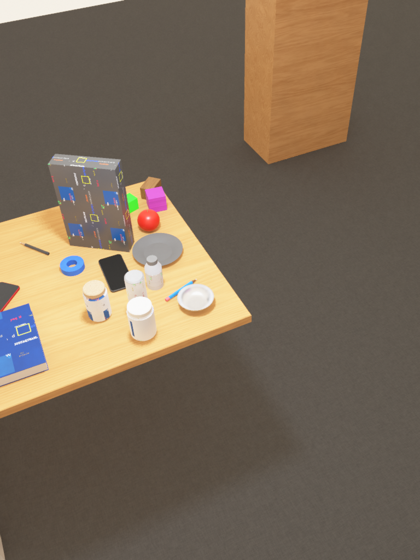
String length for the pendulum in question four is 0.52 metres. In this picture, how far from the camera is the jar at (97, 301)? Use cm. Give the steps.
True size ~ 11.6 cm
Opposite edges: (91, 280), (101, 320)
Apparent size = sqrt((101 - 91)**2 + (320 - 280)**2) = 41 px
Focal length ~ 560 px
Depth = focal length * true size / apparent size = 560 * 11.6 / 41 = 158.4 cm
